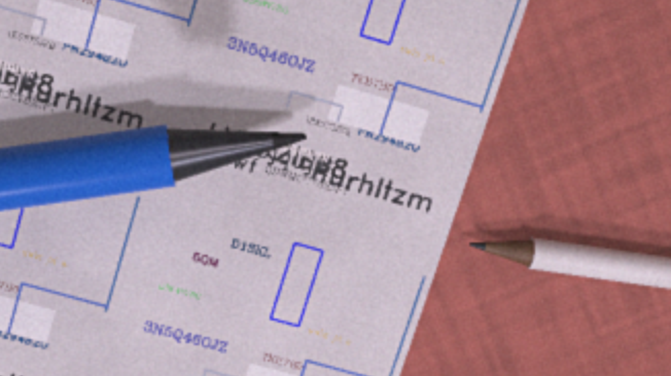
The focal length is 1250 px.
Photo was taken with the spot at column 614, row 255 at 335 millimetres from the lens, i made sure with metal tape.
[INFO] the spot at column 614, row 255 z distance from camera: 335 millimetres
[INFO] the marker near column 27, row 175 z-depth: 279 millimetres
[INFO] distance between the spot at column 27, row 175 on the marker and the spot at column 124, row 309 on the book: 45 millimetres
